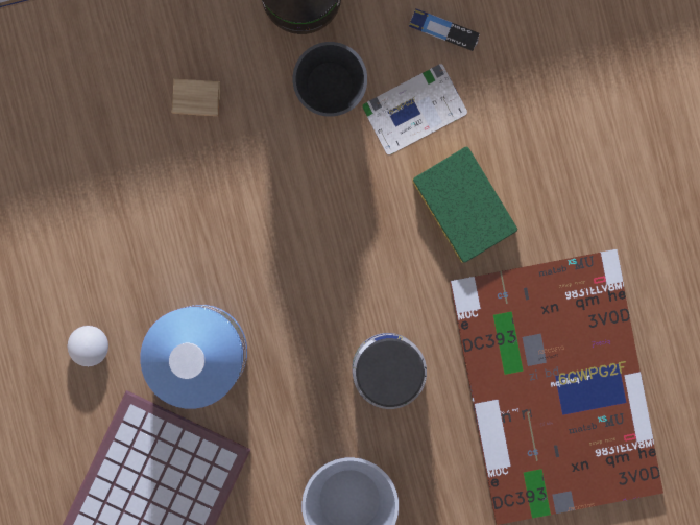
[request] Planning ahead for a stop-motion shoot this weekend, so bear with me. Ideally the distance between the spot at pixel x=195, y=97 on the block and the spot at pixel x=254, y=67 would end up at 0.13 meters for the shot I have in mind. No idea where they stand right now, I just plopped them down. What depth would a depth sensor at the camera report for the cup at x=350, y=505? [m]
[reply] 3.02 meters
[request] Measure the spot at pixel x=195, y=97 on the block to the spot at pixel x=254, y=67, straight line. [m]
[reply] 0.06 meters
